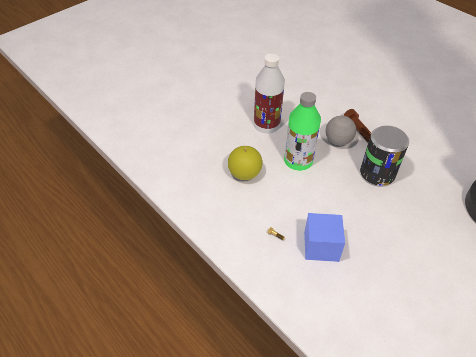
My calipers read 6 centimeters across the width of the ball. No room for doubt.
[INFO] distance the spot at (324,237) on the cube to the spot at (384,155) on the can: 20 centimeters
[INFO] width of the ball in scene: 6 centimeters
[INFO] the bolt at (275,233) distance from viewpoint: 85 centimeters
